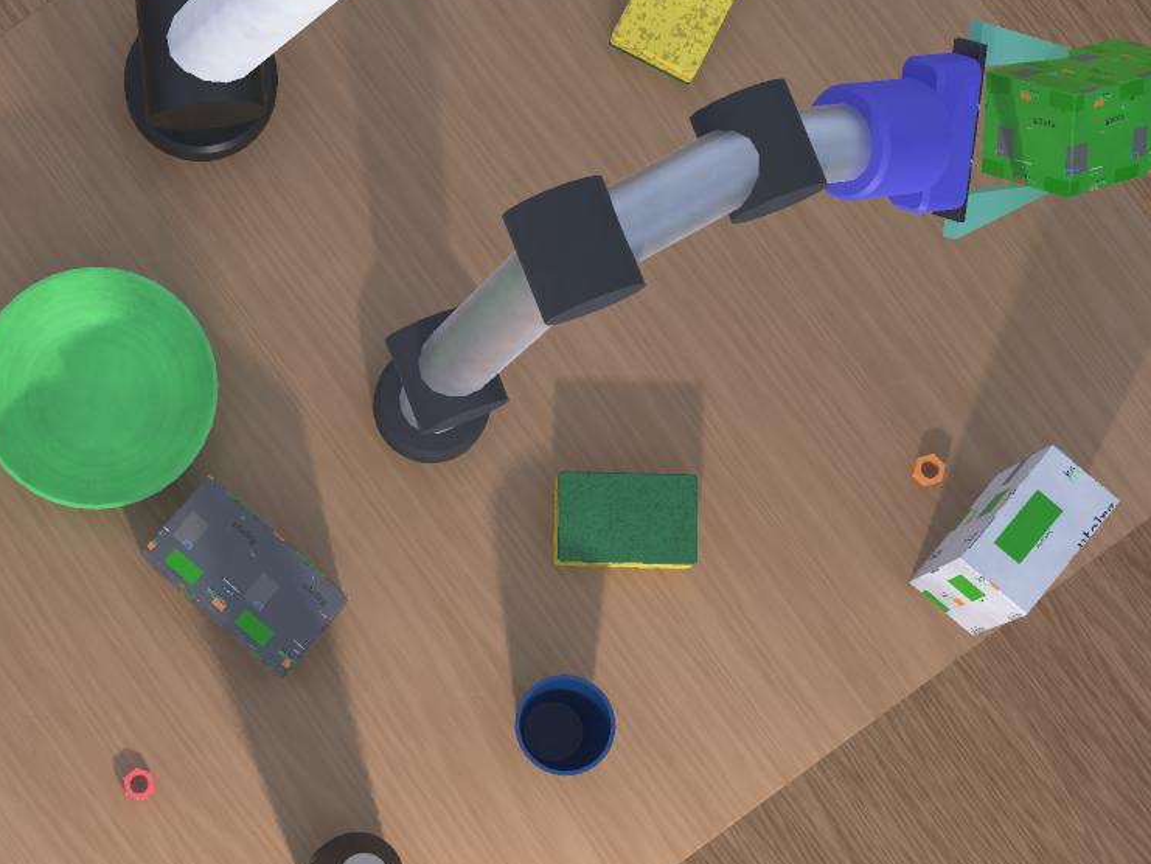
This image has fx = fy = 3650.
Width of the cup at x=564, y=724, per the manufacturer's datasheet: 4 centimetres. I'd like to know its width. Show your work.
True size ≈ 4.0 cm (your figure)
No estimate is needed, so the answer is 4.0 cm.
